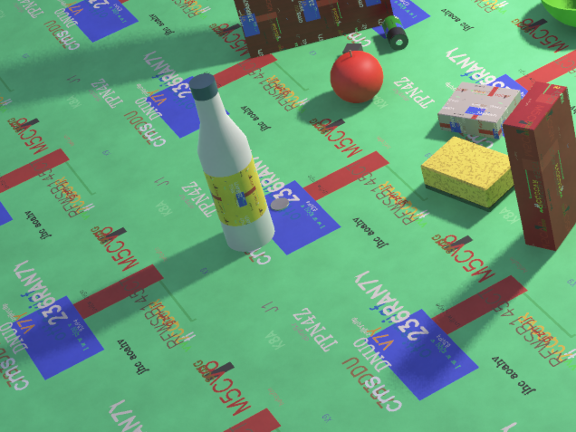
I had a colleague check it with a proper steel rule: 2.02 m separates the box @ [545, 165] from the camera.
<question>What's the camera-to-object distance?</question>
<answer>2.02 m.</answer>
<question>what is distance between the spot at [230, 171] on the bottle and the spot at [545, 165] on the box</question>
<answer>It comes to 0.38 m.</answer>
